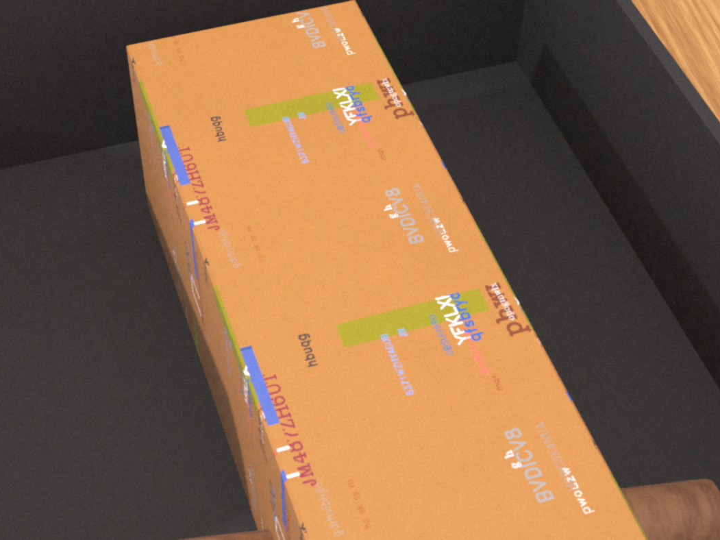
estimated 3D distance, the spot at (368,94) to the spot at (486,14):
11.2 centimetres
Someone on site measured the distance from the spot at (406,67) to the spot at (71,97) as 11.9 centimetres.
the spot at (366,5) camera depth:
47.5 centimetres
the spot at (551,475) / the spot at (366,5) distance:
21.2 centimetres
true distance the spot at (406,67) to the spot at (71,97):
11.9 centimetres
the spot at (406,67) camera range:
50.2 centimetres
